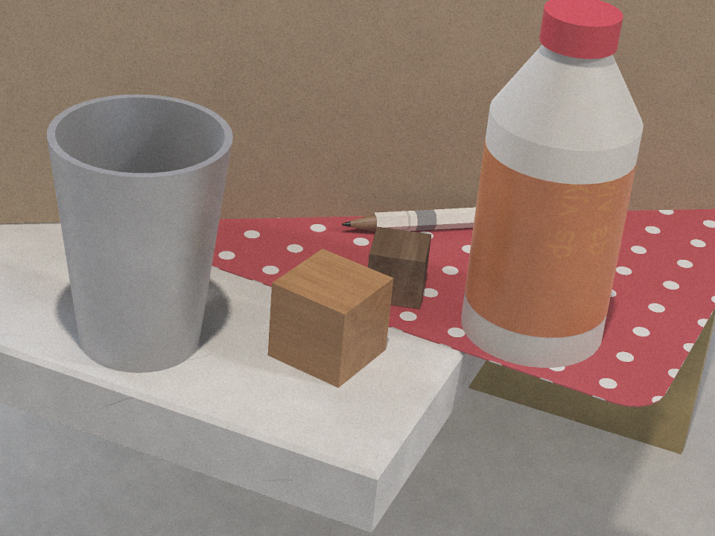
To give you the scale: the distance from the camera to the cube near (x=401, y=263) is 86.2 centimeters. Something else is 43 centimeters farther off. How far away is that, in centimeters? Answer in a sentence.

It works out to 129.2 centimeters.

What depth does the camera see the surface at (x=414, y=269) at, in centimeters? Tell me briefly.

86.3 centimeters.

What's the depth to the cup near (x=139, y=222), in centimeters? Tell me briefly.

74.3 centimeters from the camera.

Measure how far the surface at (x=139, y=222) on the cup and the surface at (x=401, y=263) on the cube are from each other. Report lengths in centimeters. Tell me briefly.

Straight line: 17.9 centimeters.

